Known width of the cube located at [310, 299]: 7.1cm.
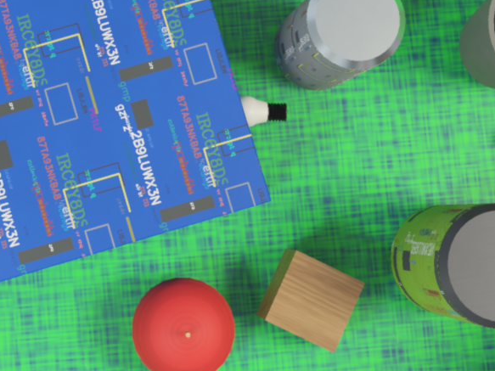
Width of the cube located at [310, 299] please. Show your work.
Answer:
Actual size: about 7.1 cm (as stated)
So the width is 7.1 cm.
